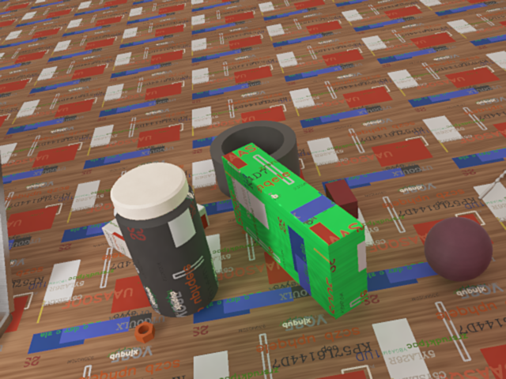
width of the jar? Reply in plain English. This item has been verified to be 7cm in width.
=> 7cm wide.
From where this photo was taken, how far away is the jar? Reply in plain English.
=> The camera is 46cm from the jar.
